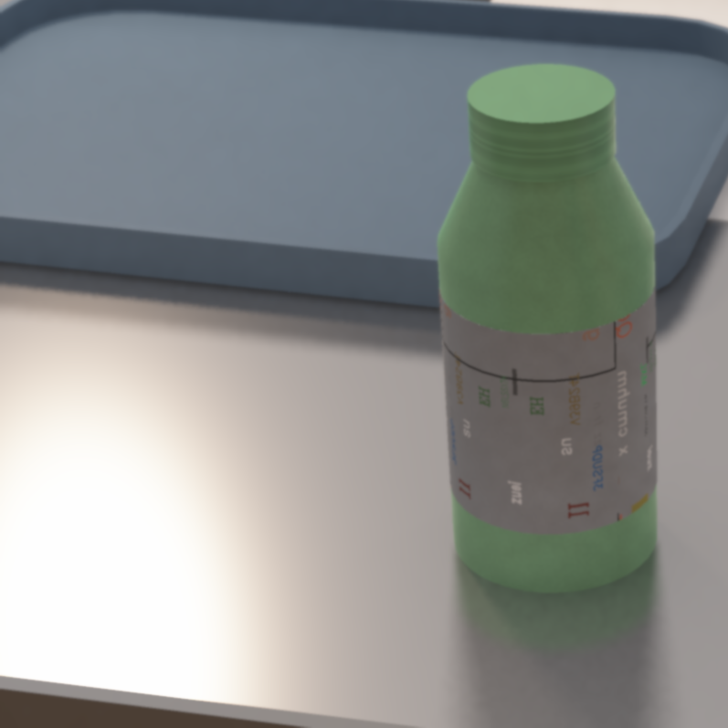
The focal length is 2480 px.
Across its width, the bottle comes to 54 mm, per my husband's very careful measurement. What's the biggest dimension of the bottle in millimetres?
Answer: 137 mm
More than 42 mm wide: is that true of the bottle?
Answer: yes
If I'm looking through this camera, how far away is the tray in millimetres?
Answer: 903 mm
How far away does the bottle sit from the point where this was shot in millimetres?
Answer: 610 mm
